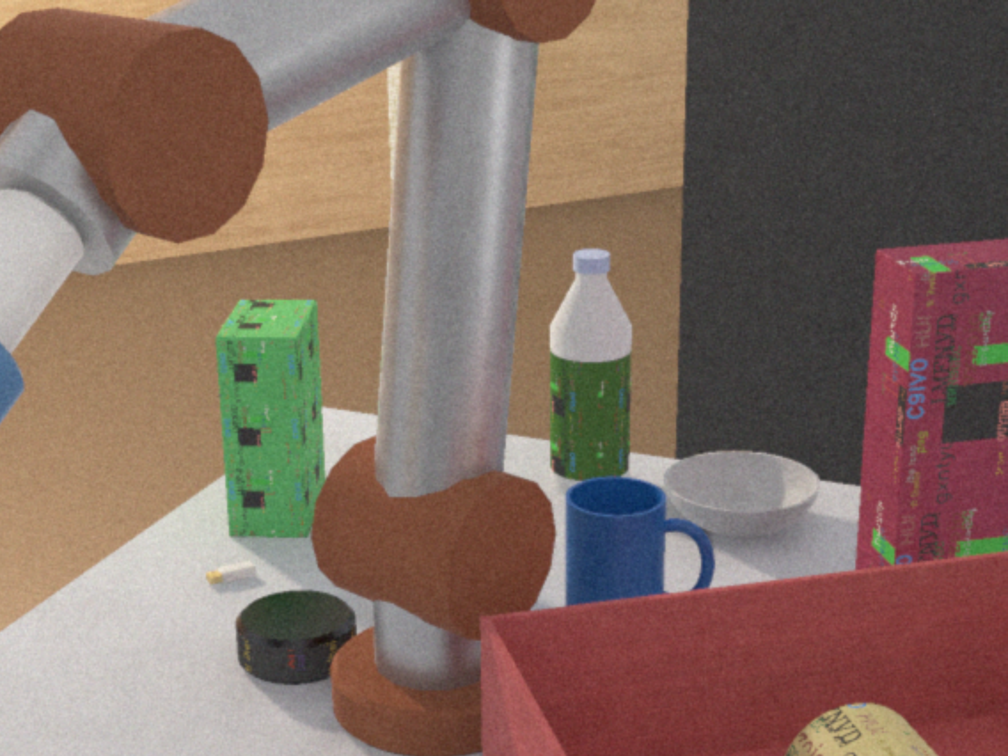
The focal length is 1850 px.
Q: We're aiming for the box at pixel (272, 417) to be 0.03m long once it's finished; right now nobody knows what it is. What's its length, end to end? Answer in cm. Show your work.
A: Depth: about 151.1 cm
Edge pixels: (265, 301), (277, 537)
Span in pixels = sqrt((277 - 265)^2 + (537 - 301)^2) = 236 px
True span = depth * span in pixels / focal length = 151.1 * 236 / 1850 = 19.3 cm
